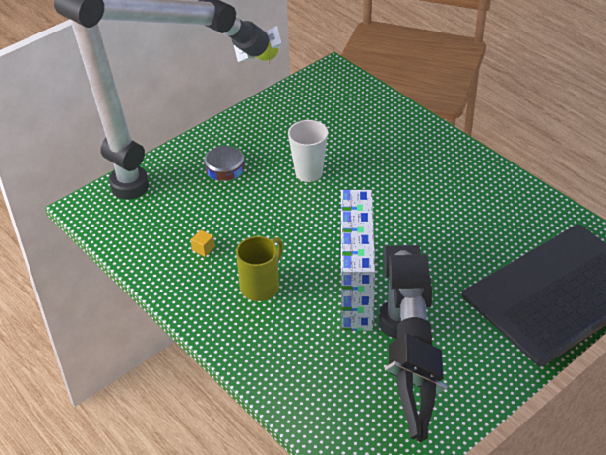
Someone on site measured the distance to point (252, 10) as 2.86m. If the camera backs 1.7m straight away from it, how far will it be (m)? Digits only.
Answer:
4.56
